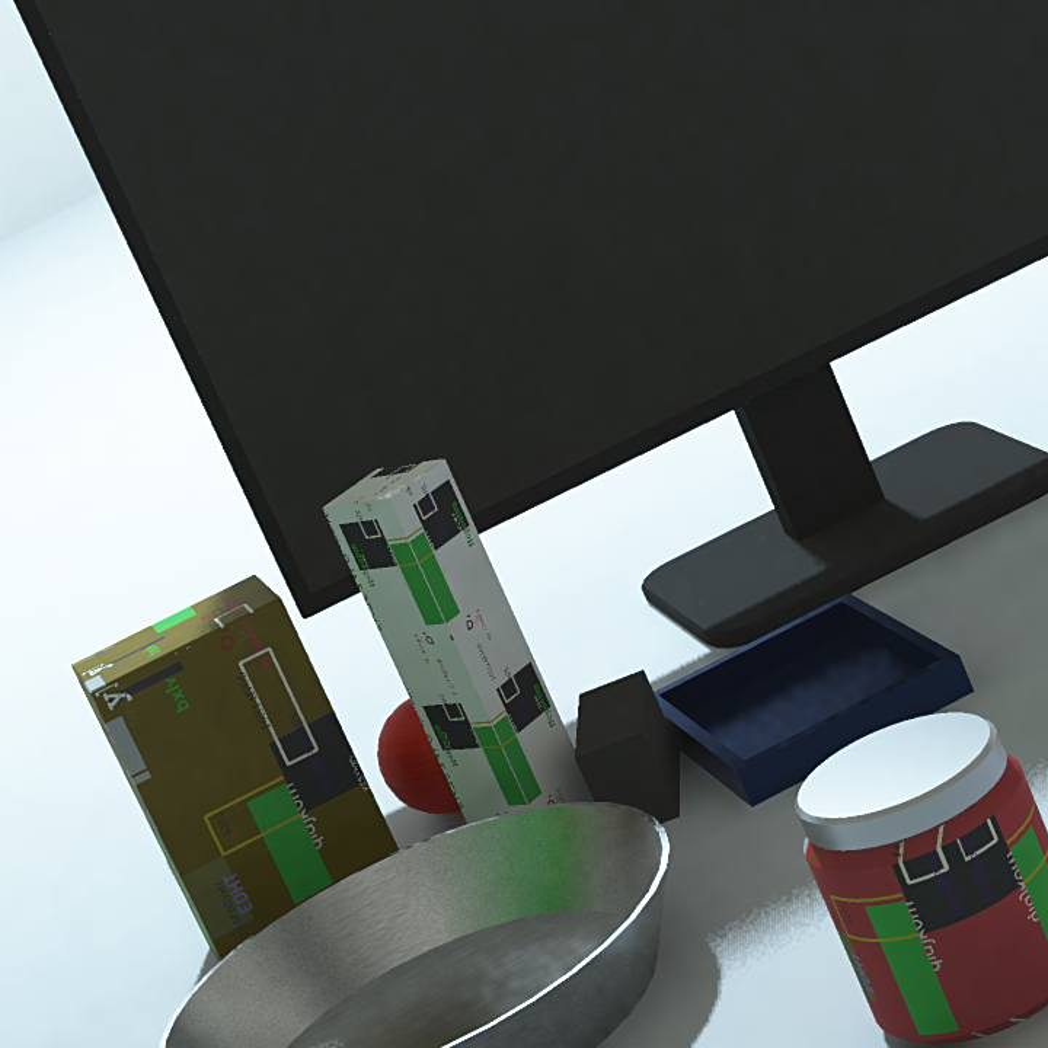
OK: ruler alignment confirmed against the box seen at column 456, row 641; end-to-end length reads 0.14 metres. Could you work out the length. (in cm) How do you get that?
True span = 14.0 cm (as stated)
Answer: 14.0 cm
